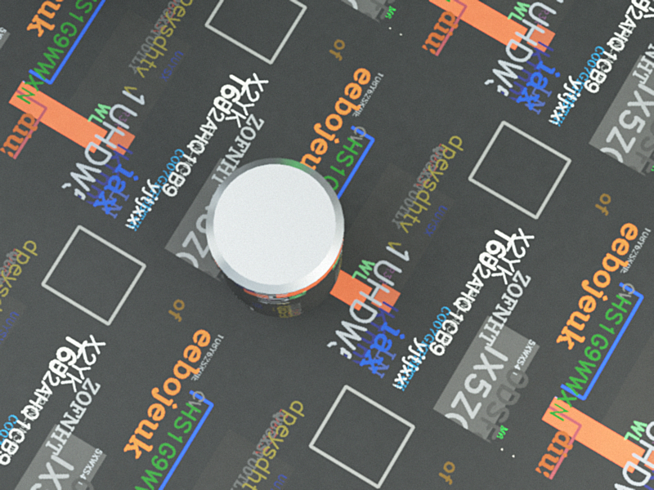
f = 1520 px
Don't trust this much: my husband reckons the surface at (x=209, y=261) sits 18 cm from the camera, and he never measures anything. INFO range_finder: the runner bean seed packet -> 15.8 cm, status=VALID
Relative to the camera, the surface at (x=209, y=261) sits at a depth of 84.4 cm.
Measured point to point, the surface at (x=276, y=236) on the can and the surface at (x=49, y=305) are 17.9 cm apart.
